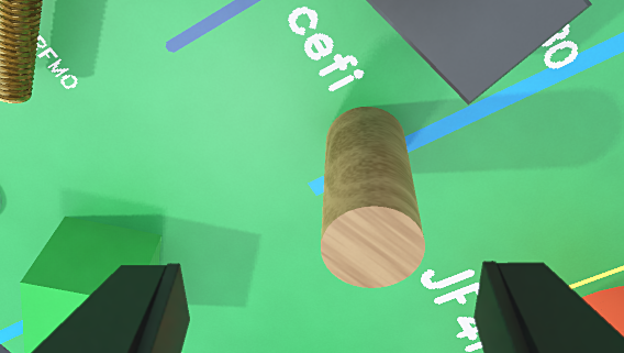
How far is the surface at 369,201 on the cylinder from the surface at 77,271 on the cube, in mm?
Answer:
115 millimetres
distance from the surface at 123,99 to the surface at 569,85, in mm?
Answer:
149 millimetres
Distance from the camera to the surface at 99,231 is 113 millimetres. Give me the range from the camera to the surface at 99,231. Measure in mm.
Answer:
113 millimetres
